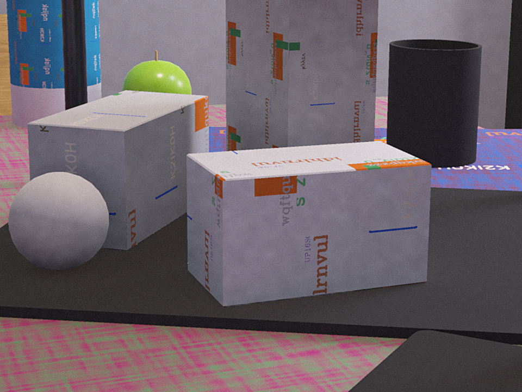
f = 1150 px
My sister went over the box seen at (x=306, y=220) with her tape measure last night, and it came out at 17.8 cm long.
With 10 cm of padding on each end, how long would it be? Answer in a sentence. That would be 37.8 cm.
